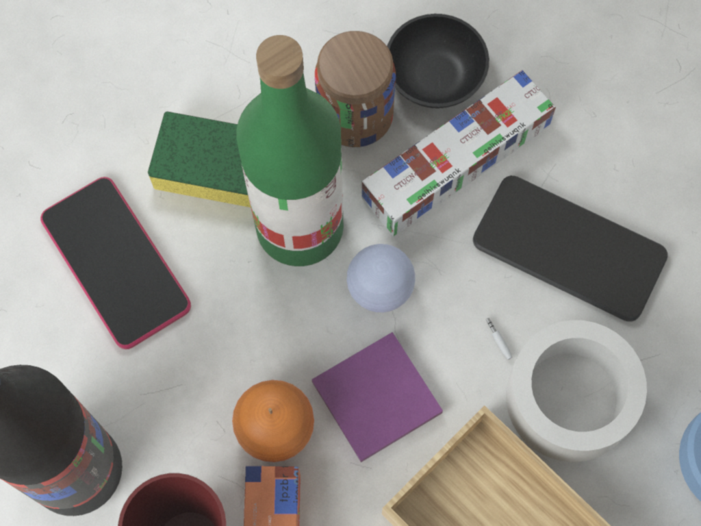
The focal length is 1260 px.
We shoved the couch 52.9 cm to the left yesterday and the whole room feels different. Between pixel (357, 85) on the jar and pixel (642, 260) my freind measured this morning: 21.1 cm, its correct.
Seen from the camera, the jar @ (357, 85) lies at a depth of 76.5 cm.
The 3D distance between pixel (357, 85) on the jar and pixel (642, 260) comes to 21.1 cm.
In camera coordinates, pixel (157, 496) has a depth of 70.6 cm.
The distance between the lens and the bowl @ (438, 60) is 84.8 cm.
